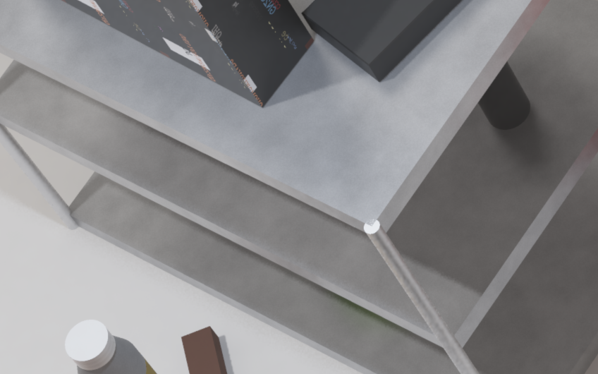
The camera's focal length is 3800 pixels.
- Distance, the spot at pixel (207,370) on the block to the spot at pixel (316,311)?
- 9 cm
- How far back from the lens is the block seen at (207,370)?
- 269 cm
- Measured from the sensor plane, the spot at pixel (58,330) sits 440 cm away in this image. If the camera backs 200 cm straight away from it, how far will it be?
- 640 cm
